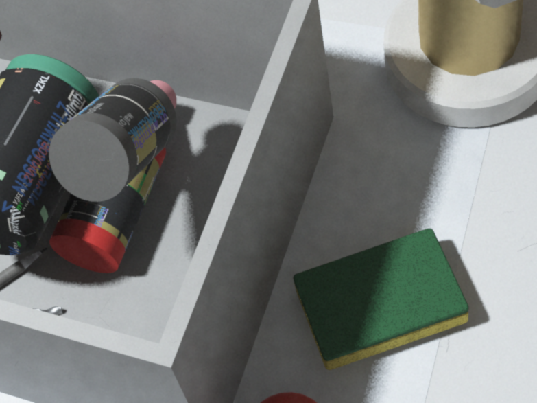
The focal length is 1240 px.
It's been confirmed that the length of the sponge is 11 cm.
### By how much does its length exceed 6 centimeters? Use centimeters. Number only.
5

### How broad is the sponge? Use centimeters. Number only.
7.4

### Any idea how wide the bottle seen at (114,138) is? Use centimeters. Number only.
5.7

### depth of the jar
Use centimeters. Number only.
87.3

